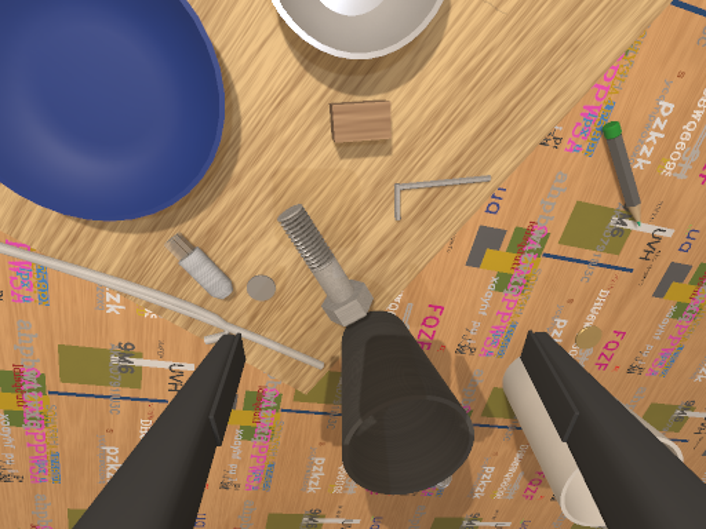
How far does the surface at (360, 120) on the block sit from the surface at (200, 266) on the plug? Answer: 142 mm.
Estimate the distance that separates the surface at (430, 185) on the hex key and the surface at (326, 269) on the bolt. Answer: 93 mm.
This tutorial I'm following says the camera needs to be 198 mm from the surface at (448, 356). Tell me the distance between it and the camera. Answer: 353 mm.
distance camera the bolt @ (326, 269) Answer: 275 mm.
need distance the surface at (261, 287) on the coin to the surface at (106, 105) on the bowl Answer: 147 mm.
